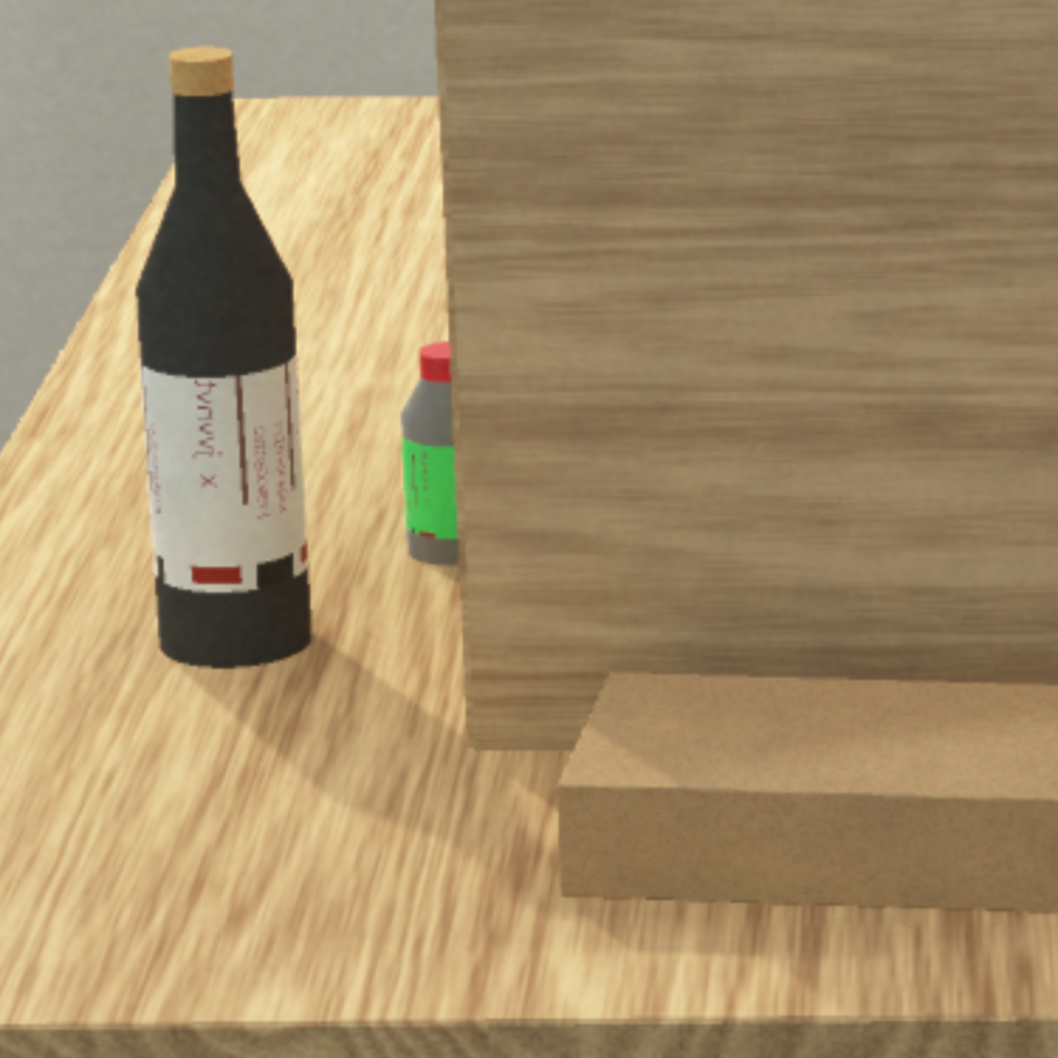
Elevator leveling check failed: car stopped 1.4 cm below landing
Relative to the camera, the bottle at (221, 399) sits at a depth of 222 cm.
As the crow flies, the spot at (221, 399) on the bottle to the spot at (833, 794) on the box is 43 cm.
